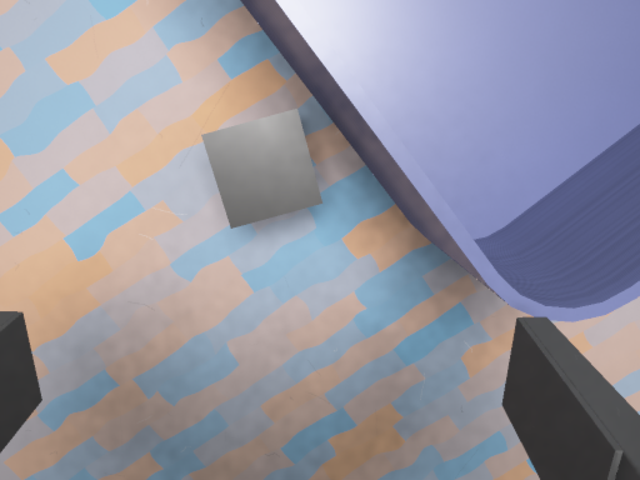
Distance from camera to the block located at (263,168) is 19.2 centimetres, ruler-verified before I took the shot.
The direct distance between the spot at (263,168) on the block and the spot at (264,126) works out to 1.5 centimetres.
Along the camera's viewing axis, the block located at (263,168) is 19.2 centimetres out.
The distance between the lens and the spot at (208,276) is 23.9 centimetres.
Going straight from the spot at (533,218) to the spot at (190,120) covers 16 centimetres.
